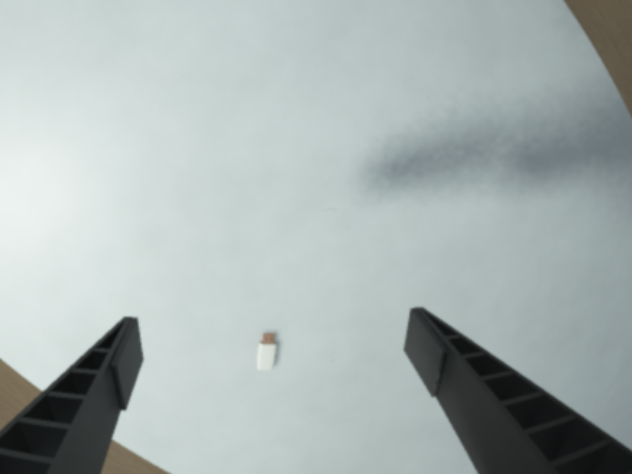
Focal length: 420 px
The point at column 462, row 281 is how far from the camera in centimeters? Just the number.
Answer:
30.5
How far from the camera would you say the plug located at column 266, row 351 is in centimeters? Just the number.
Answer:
28.2
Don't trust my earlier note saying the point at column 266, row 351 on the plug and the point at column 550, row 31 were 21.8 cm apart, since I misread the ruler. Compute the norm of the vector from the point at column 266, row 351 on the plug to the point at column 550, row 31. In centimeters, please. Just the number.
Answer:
31.6
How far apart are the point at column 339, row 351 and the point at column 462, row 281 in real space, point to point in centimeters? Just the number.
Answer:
10.4
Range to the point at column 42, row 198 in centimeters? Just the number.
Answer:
22.6
